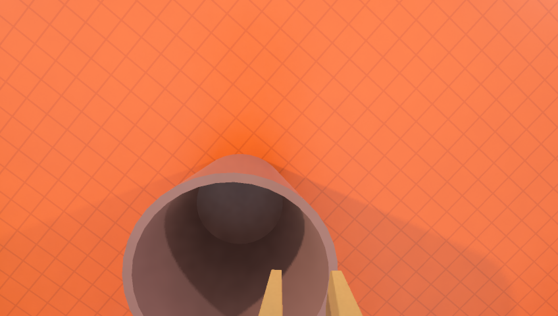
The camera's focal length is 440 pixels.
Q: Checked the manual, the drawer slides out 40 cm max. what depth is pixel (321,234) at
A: around 14.1 cm
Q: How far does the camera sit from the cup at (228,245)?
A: around 21.9 cm
